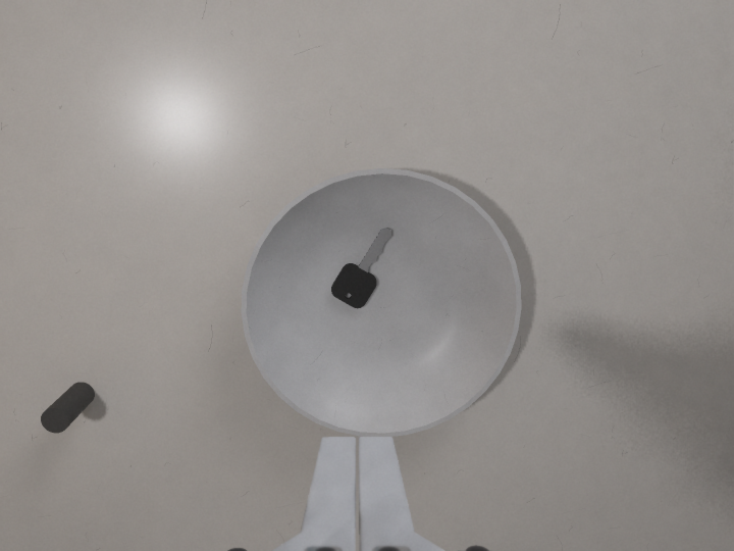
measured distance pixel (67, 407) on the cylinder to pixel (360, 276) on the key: 8 inches
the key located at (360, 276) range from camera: 14 inches
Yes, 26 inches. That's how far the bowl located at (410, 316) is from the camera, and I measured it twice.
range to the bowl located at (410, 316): 26 inches
